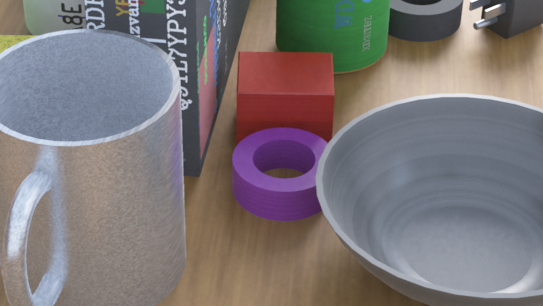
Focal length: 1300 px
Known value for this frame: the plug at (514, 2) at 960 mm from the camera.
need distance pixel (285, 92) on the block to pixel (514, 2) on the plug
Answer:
216 mm
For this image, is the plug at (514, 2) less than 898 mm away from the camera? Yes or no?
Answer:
No
